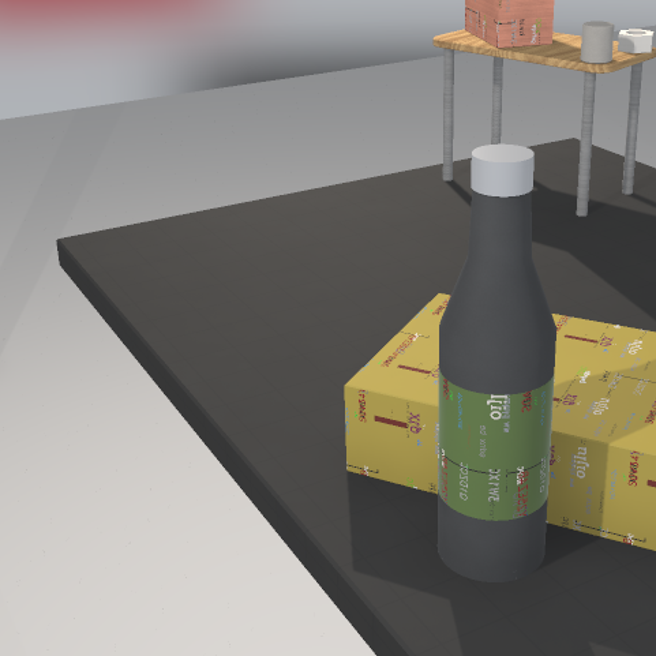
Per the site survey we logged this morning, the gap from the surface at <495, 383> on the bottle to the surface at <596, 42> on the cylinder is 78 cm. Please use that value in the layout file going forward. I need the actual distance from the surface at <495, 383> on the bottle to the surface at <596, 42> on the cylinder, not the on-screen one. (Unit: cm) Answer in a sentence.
The direct distance between the surface at <495, 383> on the bottle and the surface at <596, 42> on the cylinder works out to 78 cm.
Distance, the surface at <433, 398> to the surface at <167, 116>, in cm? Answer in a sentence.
The vector from the surface at <433, 398> to the surface at <167, 116> has a length of 576.3 cm.
